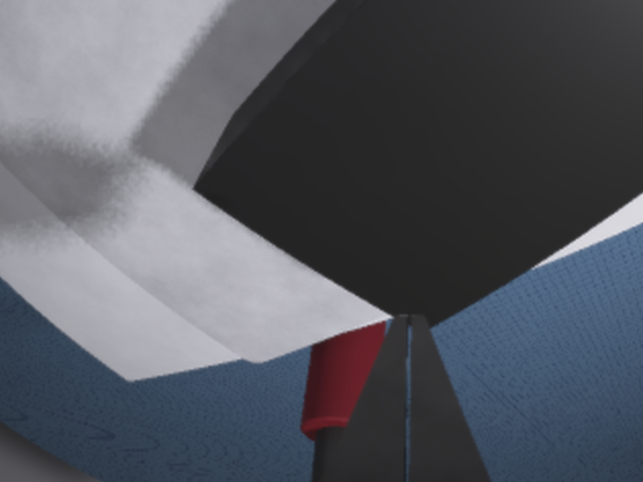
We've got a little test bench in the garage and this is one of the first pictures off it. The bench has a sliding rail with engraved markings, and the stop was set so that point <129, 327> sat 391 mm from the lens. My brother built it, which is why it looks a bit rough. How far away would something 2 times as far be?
782 mm.
